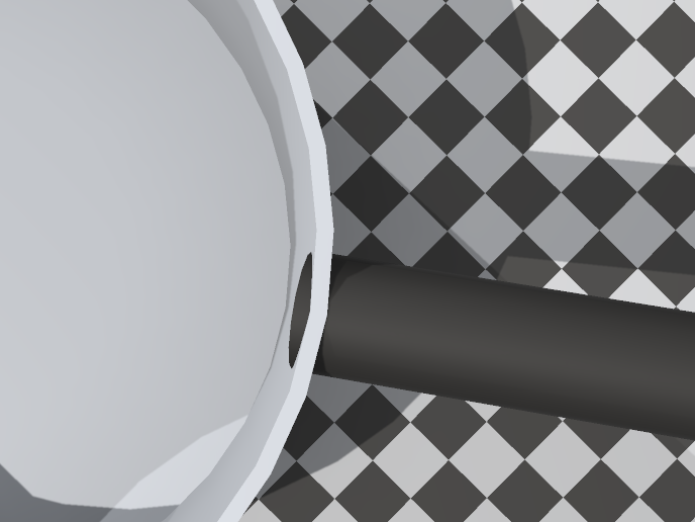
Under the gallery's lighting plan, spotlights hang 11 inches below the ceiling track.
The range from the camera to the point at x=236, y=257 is 16.1 inches.
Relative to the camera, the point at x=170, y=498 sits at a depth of 16 inches.
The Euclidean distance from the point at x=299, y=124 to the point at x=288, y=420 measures 2.1 inches.
